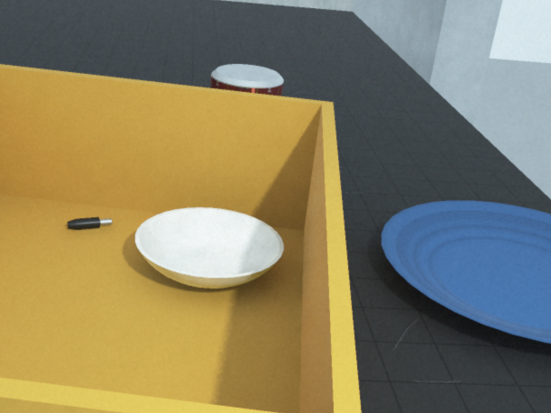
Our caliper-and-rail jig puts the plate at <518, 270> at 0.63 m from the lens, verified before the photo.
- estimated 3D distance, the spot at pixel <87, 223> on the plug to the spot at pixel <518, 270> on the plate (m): 0.37
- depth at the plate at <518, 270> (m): 0.63
